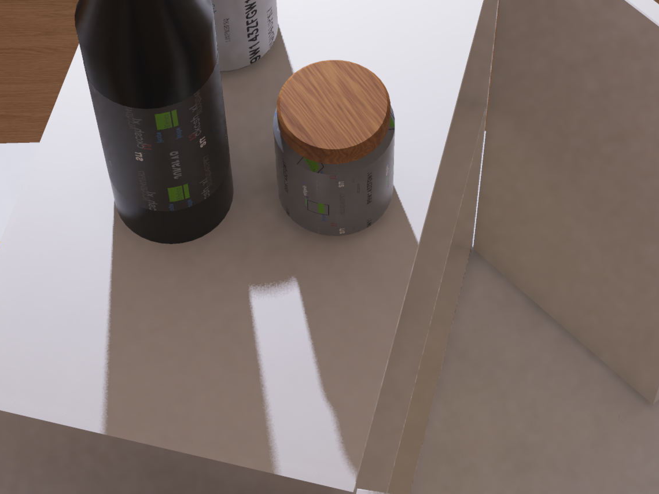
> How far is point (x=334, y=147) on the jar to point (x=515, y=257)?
0.593 m.
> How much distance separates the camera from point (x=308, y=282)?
1.118 m.
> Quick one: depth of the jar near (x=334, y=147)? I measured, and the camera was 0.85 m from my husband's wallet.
1.051 m.
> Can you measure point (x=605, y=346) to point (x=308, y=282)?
0.541 m.
